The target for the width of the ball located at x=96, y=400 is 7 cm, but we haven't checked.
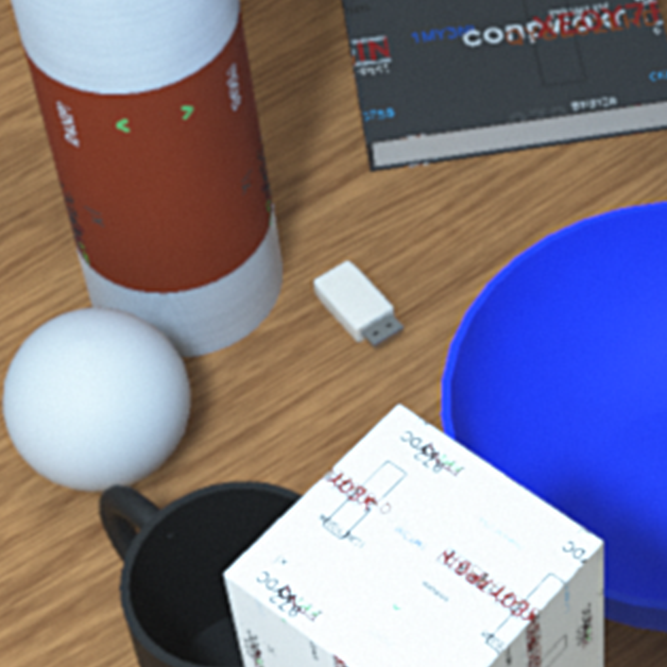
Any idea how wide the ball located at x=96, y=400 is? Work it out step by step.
Distance ≈ 87.4 cm
Endpoints: (31, 464), (162, 333)
Size in the image = sqrt((162 - 31)^2 + (464 - 333)^2) = 185 px
Focal length ≈ 2450 px
Actual size = distance * size in the image / focal length = 87.4 * 185 / 2450 = 6.6 cm
